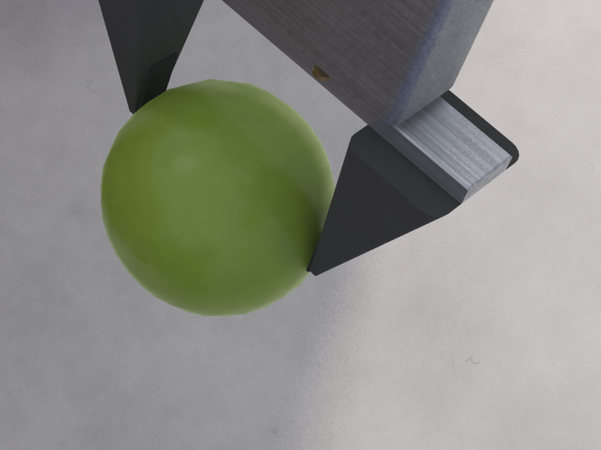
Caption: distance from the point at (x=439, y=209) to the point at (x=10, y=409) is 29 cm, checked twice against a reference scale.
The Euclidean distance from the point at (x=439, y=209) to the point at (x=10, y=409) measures 29 cm.
